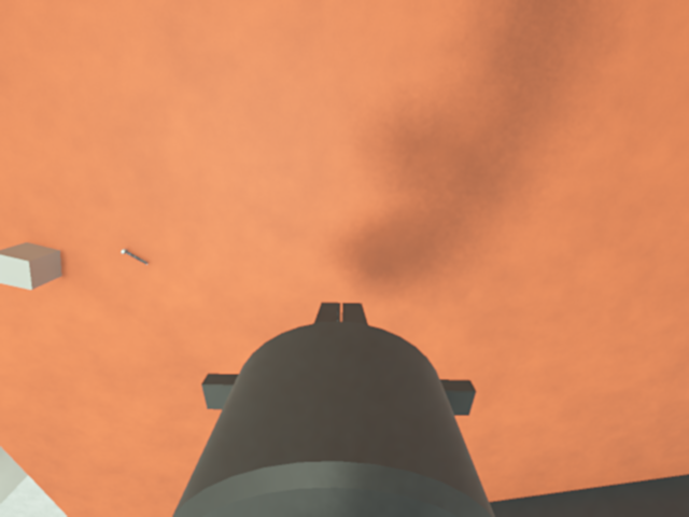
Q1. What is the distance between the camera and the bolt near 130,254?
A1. 25.2 centimeters

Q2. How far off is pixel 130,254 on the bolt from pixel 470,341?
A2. 35.9 centimeters

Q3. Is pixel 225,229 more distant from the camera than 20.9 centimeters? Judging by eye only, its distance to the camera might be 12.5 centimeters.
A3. yes

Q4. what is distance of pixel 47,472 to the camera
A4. 36.3 centimeters

